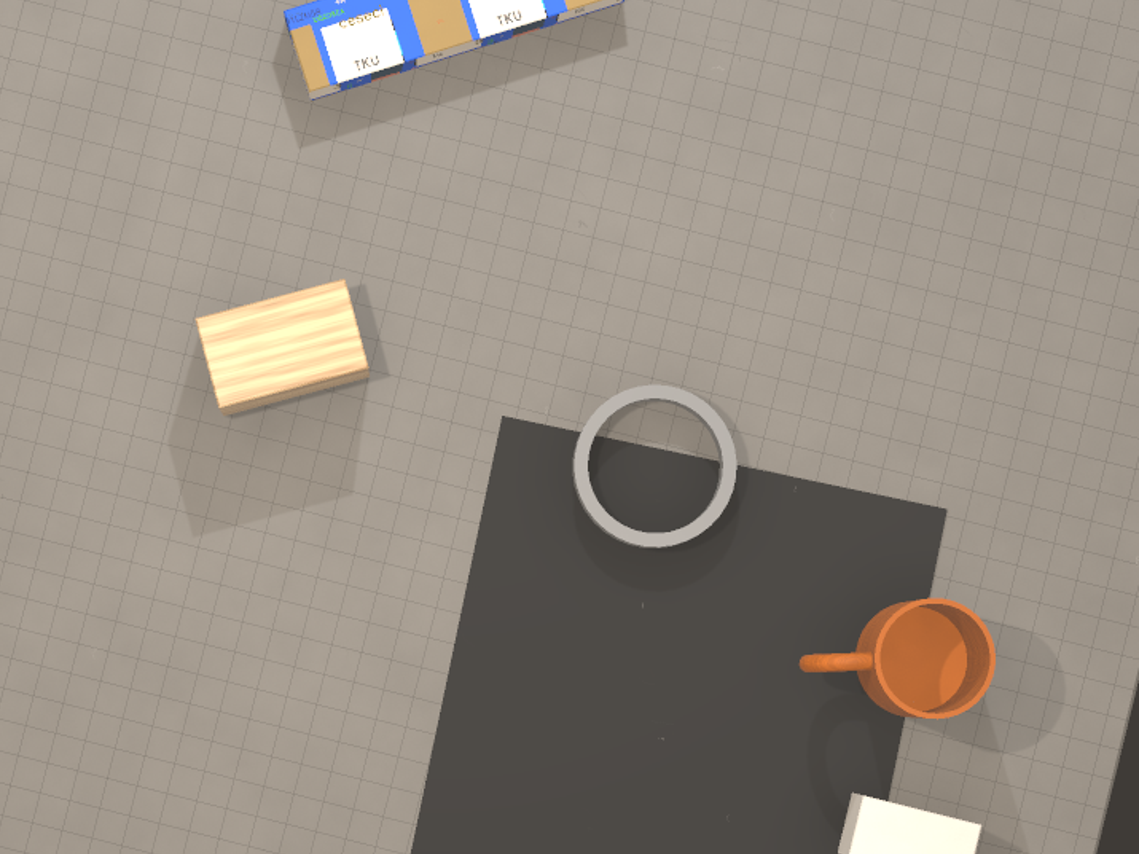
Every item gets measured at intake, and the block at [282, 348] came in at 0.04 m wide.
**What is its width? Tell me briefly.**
Based on your figure, 0.04 m.

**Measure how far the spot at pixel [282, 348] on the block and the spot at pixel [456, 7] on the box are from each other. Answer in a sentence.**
It comes to 0.16 m.

